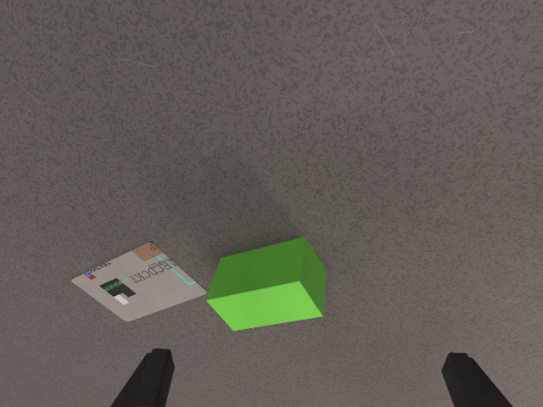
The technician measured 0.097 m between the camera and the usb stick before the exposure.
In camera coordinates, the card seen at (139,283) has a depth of 0.271 m.
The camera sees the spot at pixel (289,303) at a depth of 0.208 m.
